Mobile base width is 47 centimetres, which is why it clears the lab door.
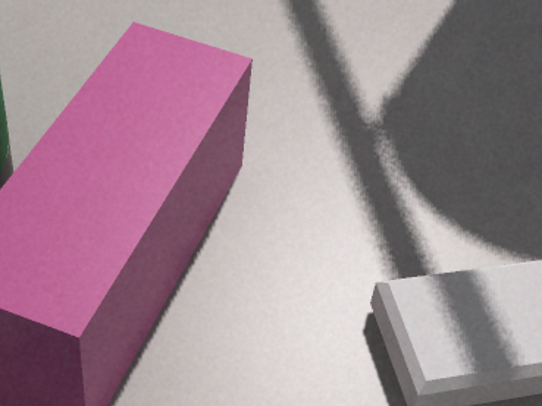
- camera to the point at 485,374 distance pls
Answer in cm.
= 21.1
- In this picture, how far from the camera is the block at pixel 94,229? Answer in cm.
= 19.6
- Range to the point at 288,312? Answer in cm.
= 23.1
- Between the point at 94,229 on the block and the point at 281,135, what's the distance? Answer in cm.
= 8.7
